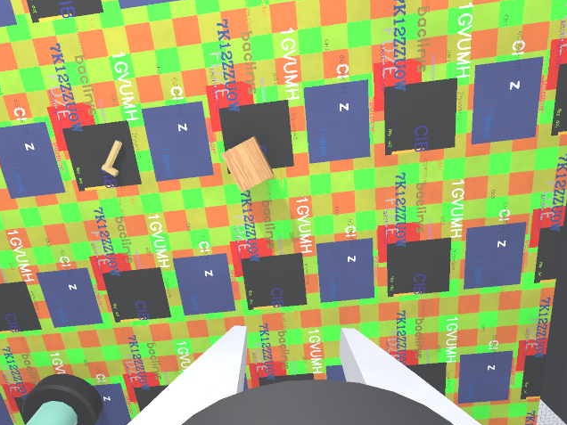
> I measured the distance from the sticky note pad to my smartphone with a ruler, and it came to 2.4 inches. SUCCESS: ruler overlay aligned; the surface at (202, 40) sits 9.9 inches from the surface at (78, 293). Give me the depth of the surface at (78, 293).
11 inches.
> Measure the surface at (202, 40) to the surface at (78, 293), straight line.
9.9 inches.
